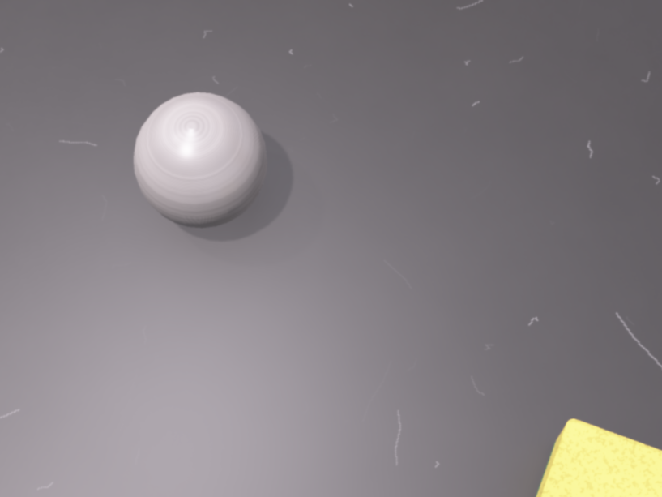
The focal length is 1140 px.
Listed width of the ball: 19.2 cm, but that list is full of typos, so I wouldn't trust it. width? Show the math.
Depth ≈ 55.7 cm
Edges: (134, 160), (266, 160)
Size in pixels = 266 - 134 = 132 px
Physical size = depth × size in pixels / focal length = 55.7 × 132 / 1140 = 6.4 cm
